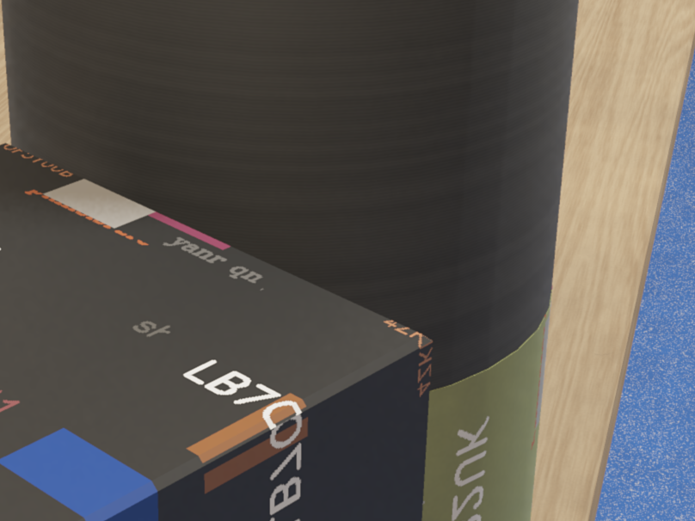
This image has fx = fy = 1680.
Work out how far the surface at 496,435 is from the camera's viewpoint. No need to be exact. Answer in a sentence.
The surface at 496,435 is at a depth of 26 cm.

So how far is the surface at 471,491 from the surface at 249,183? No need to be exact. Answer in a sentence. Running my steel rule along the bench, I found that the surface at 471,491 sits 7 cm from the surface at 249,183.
The Euclidean distance from the surface at 471,491 to the surface at 249,183 measures 7 cm.

